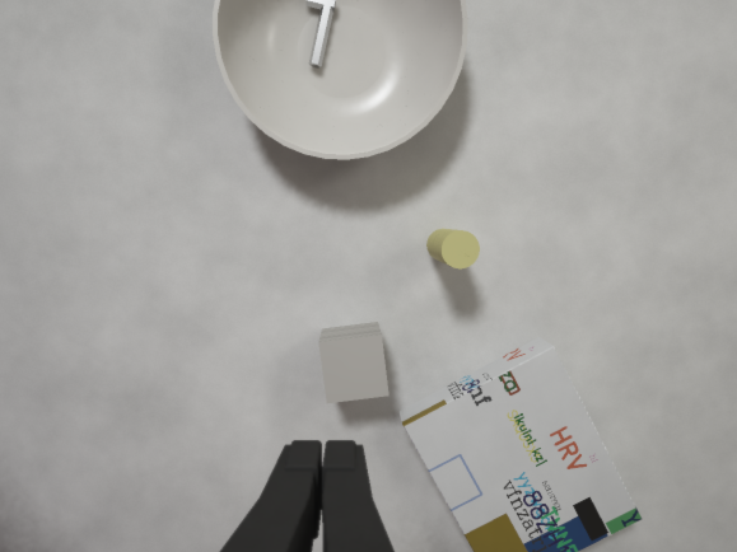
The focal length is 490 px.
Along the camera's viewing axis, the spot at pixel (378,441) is 14.4 inches out.
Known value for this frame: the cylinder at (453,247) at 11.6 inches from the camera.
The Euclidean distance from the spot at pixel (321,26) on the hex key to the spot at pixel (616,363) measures 12.3 inches.
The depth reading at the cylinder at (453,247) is 11.6 inches.
